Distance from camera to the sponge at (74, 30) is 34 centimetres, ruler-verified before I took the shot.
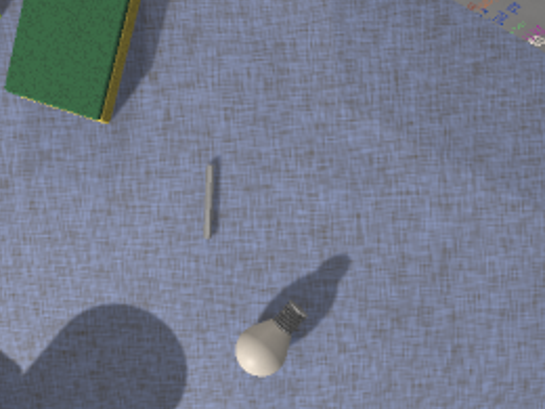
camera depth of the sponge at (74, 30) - 34 centimetres
